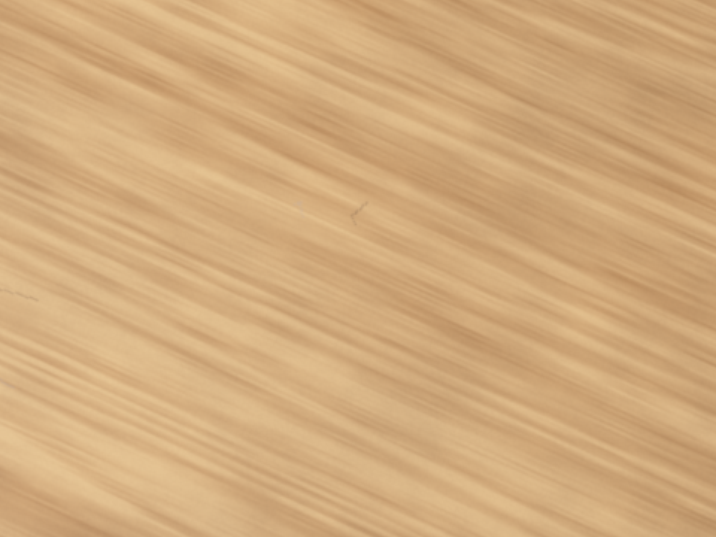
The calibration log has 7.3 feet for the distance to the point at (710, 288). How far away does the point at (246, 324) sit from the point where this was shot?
7.1 feet.
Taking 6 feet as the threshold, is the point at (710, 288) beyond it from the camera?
Yes.
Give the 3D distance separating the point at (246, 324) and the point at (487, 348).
0.3 feet.
